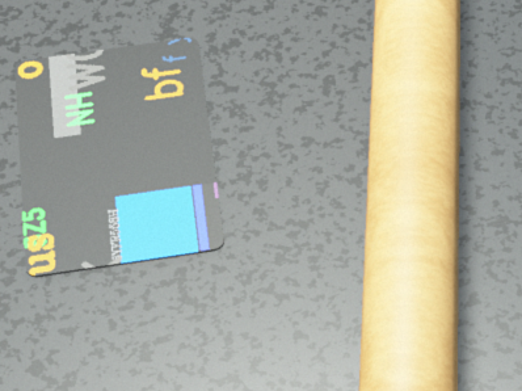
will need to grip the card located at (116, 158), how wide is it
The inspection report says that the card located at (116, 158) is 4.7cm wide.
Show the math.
True size: about 4.7 cm, as given
There's nothing to calculate: the width is 4.7 cm.
